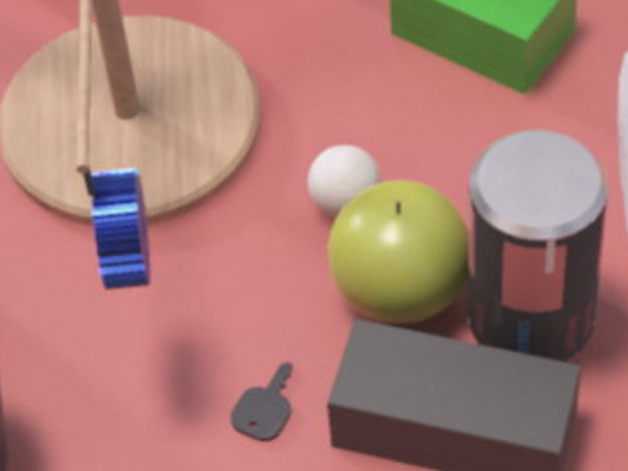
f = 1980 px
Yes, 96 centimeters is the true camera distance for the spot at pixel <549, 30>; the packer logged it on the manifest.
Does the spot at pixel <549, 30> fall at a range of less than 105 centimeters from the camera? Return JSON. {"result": true}
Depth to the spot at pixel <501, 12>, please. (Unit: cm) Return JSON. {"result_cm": 95}
